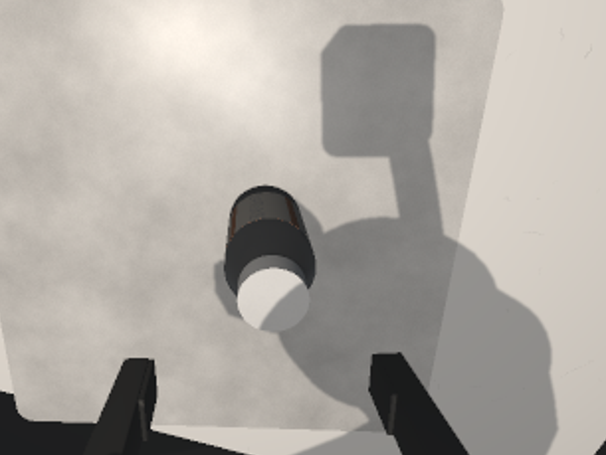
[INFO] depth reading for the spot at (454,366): 34.1cm
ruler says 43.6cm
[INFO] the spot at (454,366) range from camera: 43.6cm
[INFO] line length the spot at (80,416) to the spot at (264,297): 29.2cm
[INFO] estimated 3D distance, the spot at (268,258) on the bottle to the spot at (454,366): 26.1cm
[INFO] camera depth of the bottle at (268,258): 25.2cm
